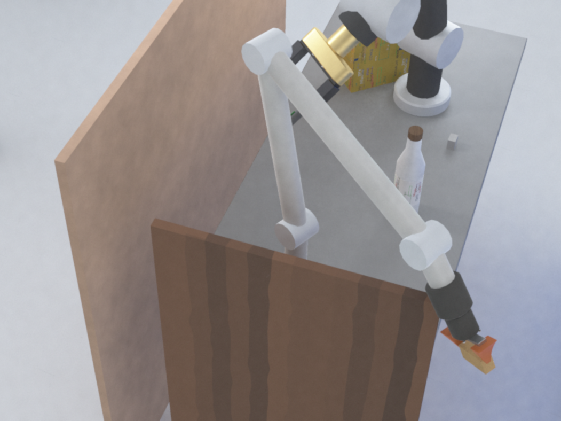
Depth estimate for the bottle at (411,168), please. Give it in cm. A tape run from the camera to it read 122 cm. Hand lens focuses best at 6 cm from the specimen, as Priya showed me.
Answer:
122 cm
